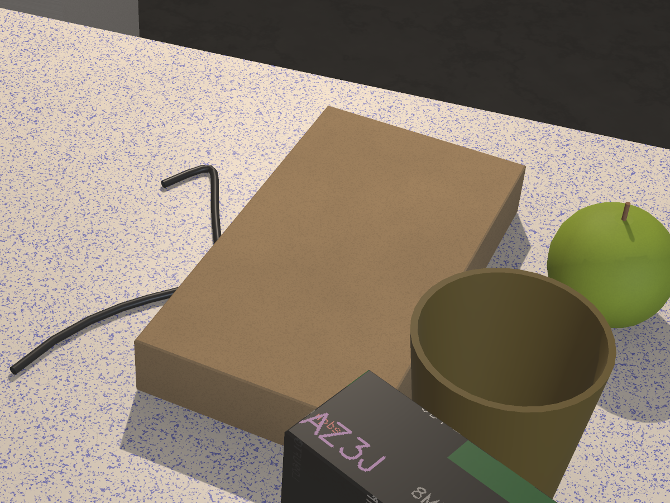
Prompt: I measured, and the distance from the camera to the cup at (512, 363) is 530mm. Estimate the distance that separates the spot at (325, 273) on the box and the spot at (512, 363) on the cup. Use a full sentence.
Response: Taking depth into account, the spot at (325, 273) on the box and the spot at (512, 363) on the cup are 107mm apart.

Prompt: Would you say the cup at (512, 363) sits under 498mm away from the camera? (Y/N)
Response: N

